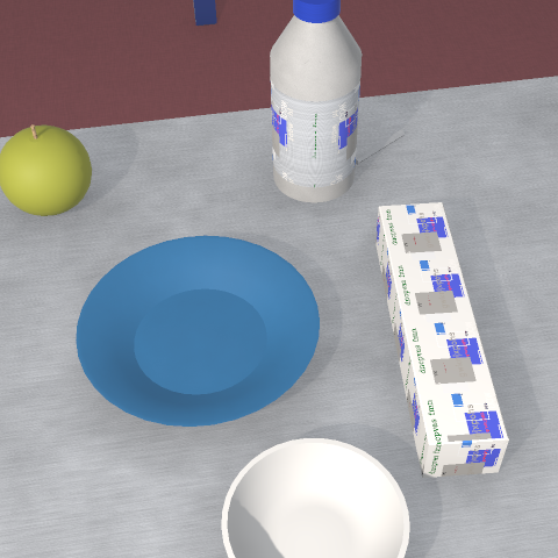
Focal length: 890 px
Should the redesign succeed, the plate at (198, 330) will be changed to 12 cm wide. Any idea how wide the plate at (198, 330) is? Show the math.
Distance: about 54.3 cm
Edges: (77, 331), (319, 331)
Apparent size = 319 - 77 = 242 px
True size = distance * apparent size / focal length = 54.3 * 242 / 890 = 14.8 cm
